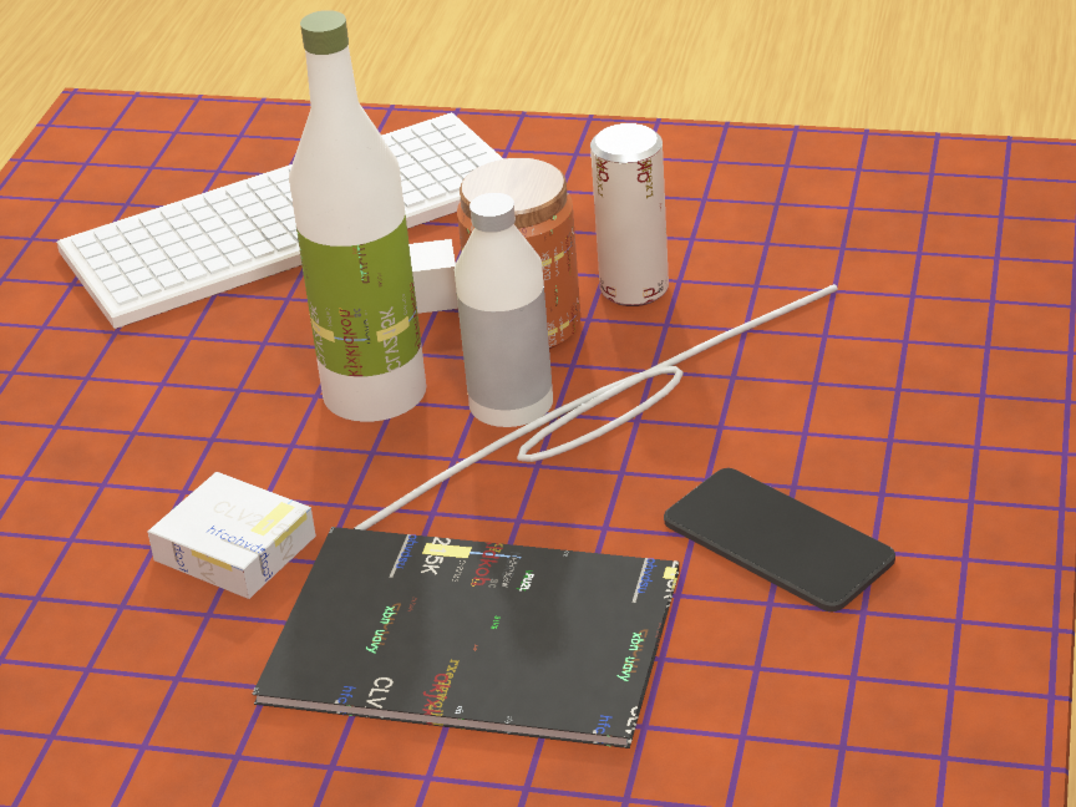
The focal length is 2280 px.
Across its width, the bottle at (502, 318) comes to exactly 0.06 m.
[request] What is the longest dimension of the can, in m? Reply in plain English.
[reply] It's 0.14m long.
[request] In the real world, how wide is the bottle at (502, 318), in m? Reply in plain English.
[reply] From what you told me, 0.06m.
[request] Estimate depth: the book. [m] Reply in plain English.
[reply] It's 1.45m away.
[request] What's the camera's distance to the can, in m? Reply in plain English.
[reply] The camera is 1.7m from the can.
